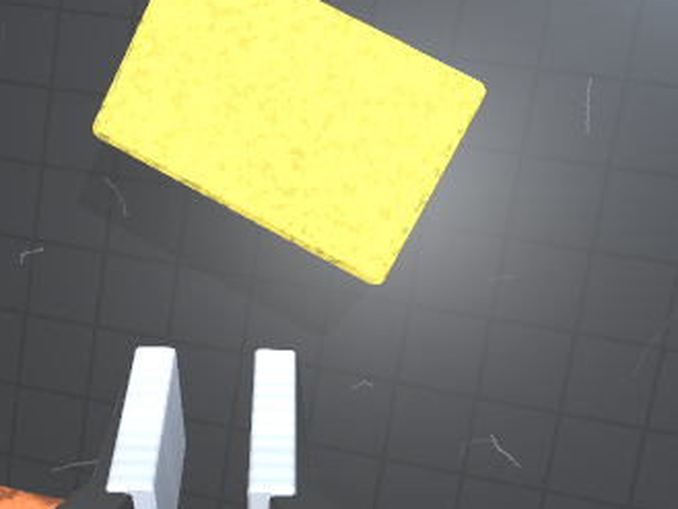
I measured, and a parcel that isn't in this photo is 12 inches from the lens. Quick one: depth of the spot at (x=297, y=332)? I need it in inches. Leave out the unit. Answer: 10
